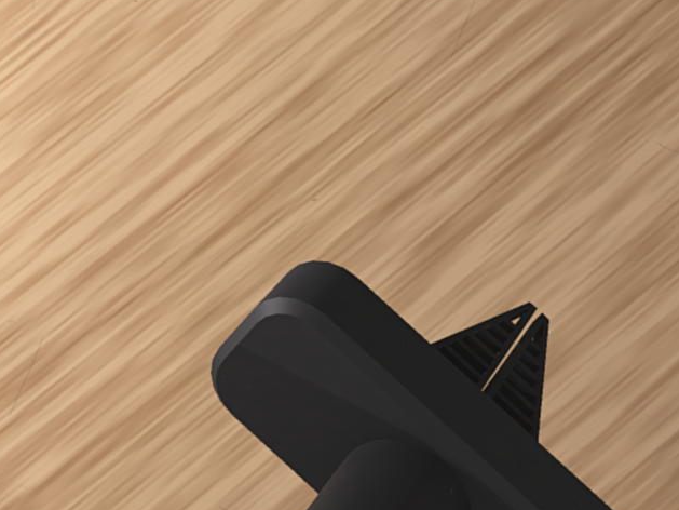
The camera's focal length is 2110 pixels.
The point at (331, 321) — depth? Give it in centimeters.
around 60.1 centimetres
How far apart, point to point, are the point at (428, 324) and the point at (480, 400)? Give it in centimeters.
around 27 centimetres
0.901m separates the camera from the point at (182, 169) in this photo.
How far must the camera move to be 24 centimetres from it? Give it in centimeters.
66.1 centimetres
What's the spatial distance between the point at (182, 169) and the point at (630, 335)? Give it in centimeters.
around 20.2 centimetres
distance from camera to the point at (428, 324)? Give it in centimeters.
around 88.6 centimetres
